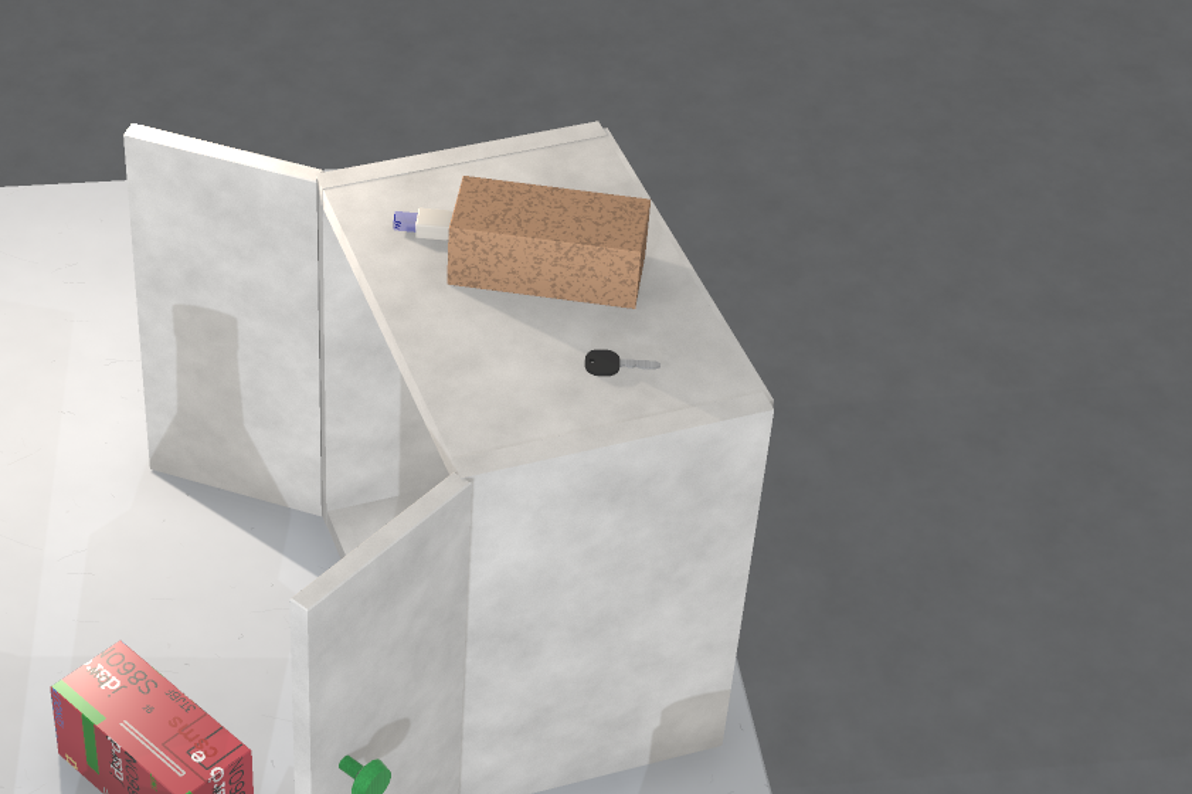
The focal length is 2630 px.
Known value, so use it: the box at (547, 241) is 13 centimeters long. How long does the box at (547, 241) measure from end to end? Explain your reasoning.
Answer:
True size = 13.0 cm (your figure)
Answer: 13.0 cm
